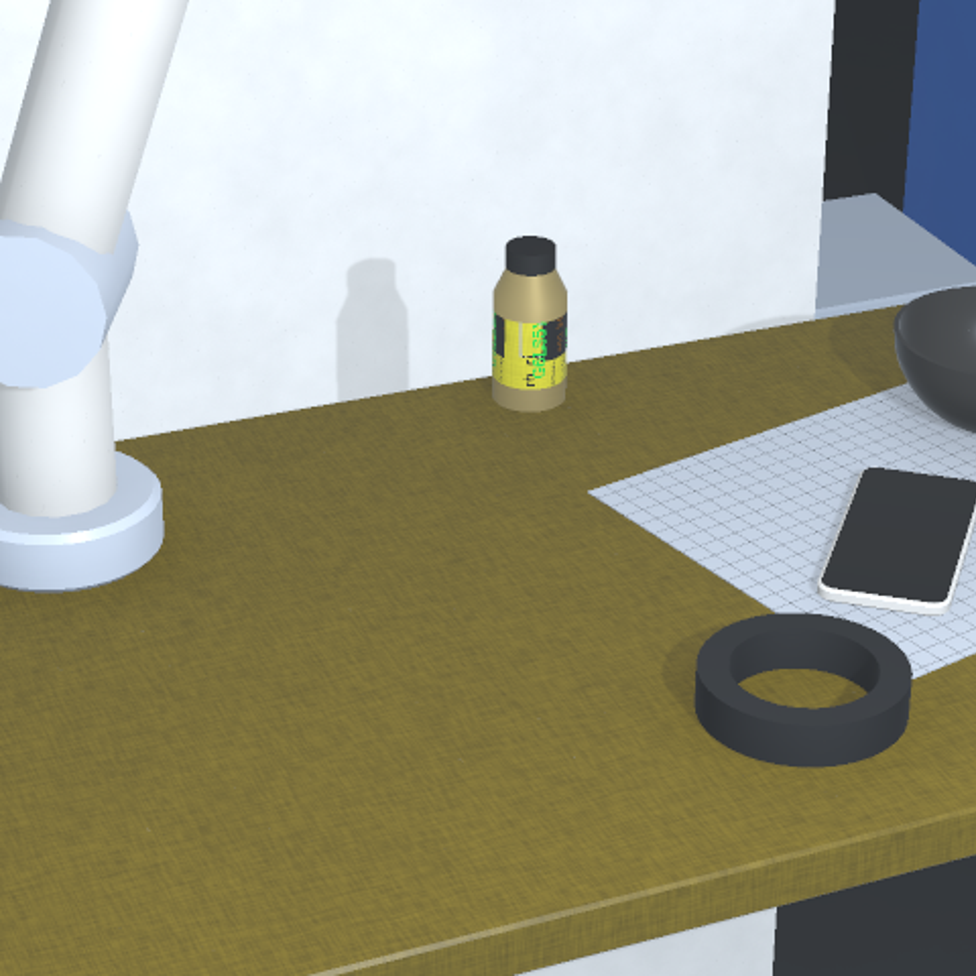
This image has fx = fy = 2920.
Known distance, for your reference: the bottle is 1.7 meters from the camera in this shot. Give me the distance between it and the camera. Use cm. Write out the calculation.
Distance from the camera: about 170.0 cm, as given
Answer: 170.0 cm
